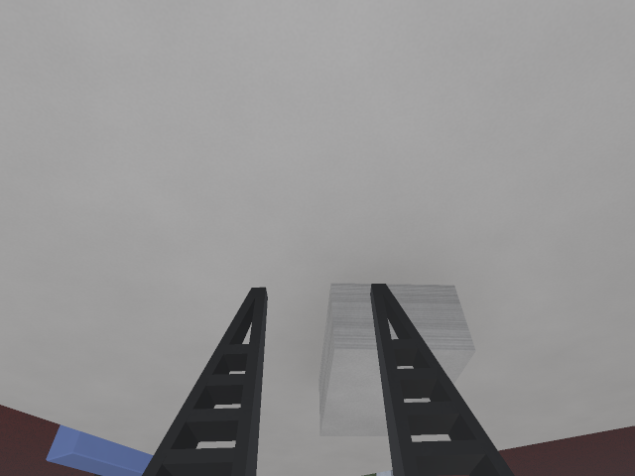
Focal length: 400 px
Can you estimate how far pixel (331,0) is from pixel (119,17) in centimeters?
That's roughly 4.7 cm.

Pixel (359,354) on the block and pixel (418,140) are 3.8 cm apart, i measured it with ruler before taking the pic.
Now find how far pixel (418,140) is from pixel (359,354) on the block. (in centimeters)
3.8 cm

